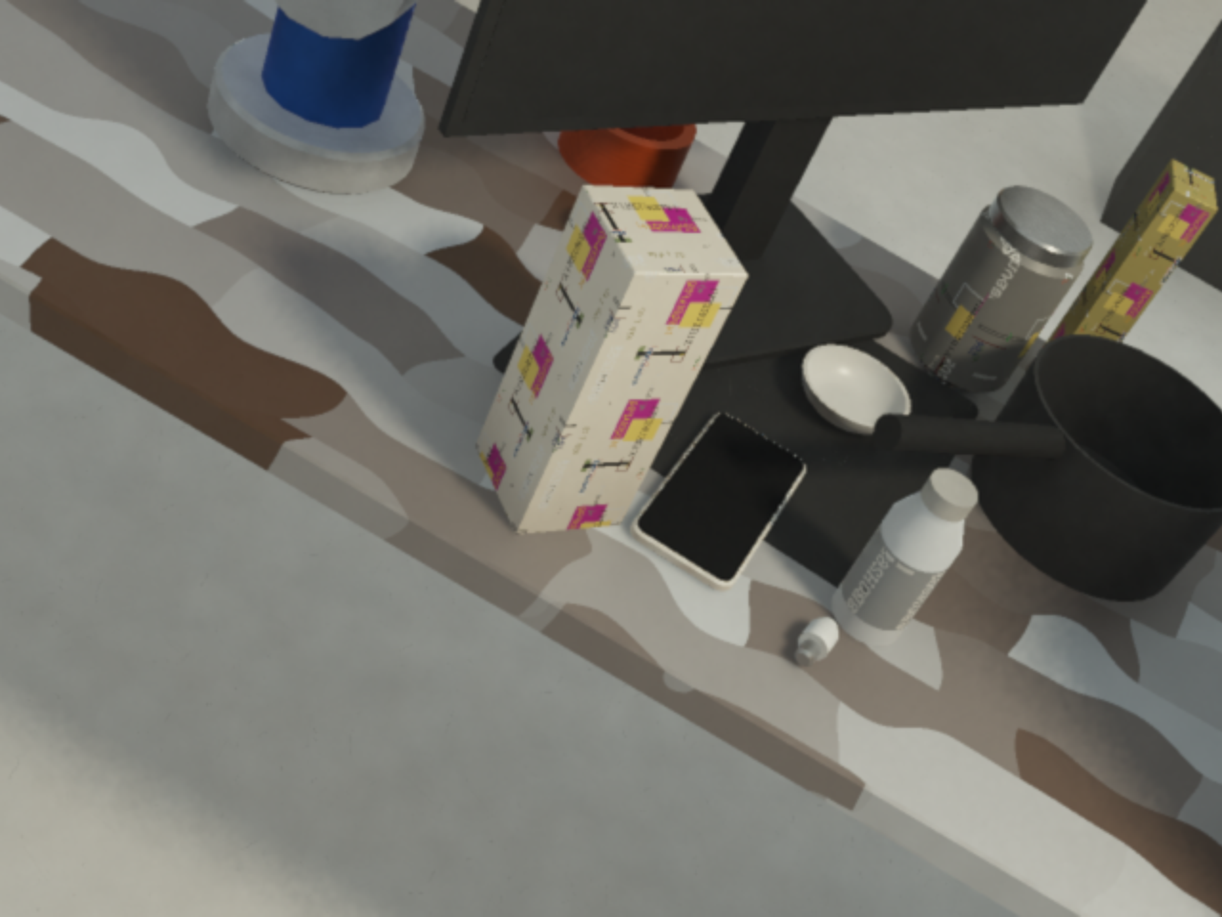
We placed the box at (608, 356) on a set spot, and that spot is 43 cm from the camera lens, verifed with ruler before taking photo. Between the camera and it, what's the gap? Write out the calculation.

Depth = 43.0 cm (your figure)
No estimate is needed, so the answer is 43.0 cm.
